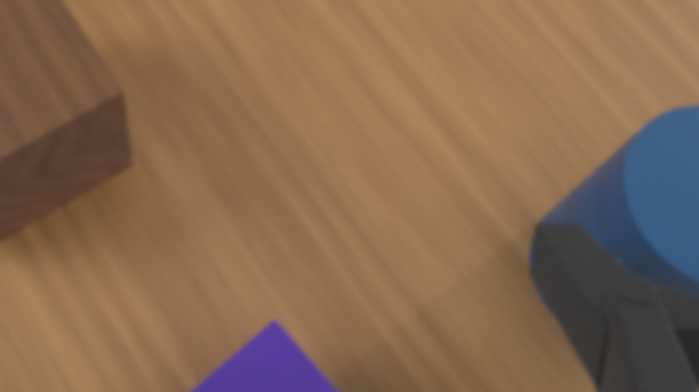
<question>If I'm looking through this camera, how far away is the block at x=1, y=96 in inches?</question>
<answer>6.3</answer>
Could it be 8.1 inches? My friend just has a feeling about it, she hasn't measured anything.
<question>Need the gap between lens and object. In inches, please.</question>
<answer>6.3</answer>
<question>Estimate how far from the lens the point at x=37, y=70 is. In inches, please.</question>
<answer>6.4</answer>
